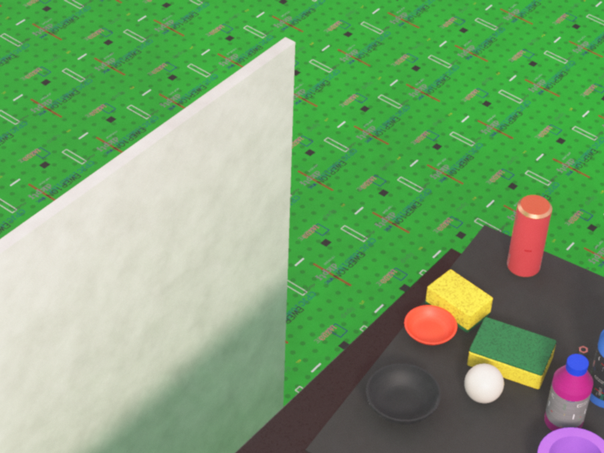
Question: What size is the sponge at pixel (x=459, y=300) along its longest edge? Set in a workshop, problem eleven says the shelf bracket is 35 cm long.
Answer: 9 cm

